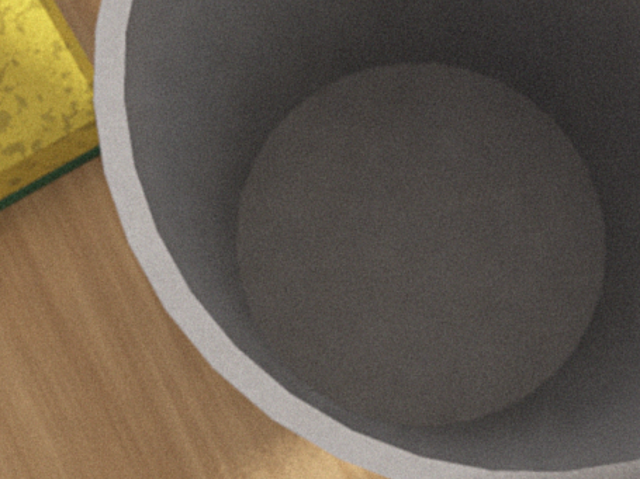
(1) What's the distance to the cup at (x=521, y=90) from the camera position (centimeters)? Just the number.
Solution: 29.4
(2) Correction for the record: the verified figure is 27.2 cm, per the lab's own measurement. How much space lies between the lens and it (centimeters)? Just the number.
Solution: 27.2
